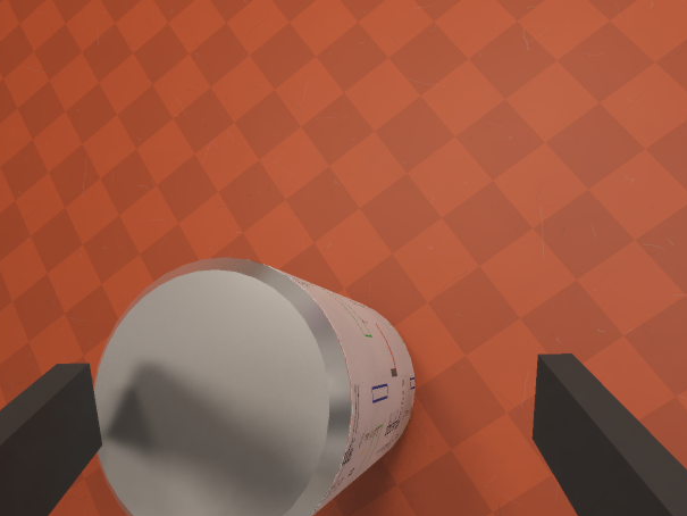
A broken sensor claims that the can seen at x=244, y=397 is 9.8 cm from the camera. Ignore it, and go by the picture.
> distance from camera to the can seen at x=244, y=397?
12.5 cm.
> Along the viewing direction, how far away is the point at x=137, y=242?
27.5 cm.
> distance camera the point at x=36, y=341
28.2 cm.
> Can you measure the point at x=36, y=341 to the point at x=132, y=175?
10.5 cm.
